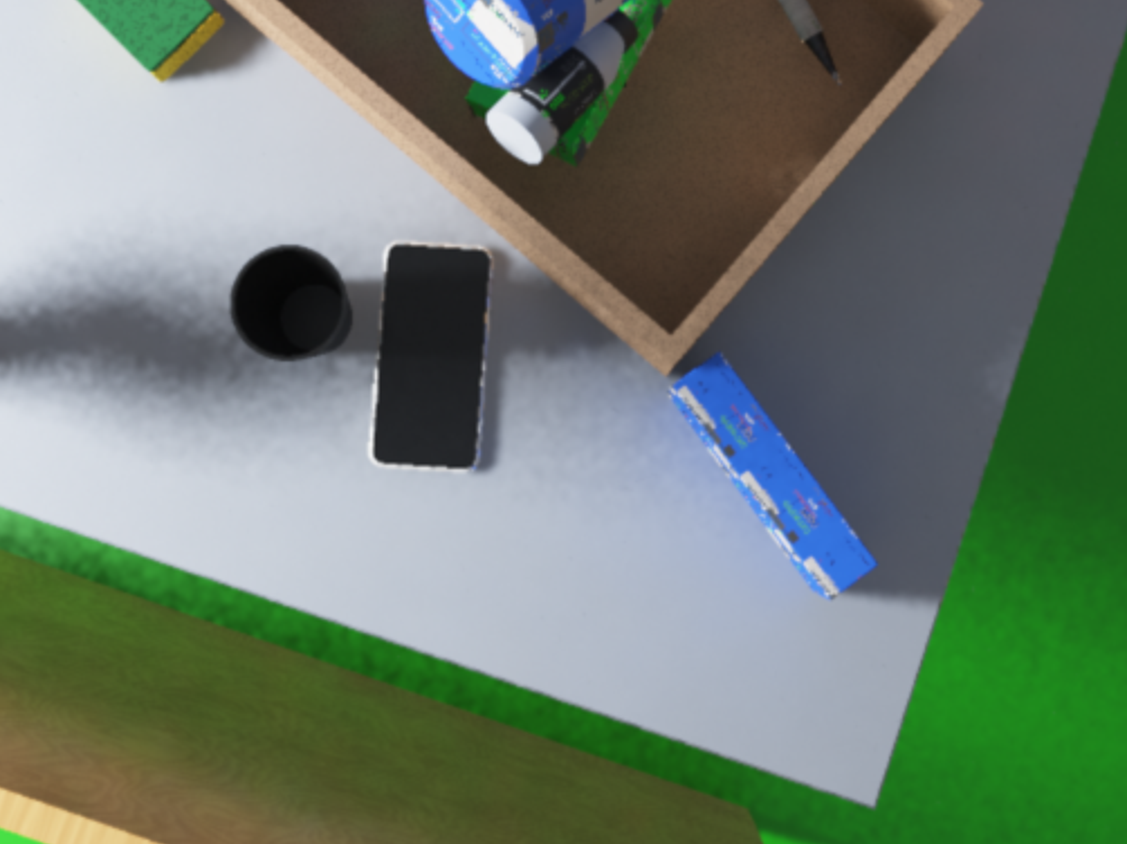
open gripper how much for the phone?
73 millimetres

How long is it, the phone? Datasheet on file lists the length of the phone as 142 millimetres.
142 millimetres

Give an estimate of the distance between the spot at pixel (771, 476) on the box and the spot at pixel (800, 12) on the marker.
304 millimetres

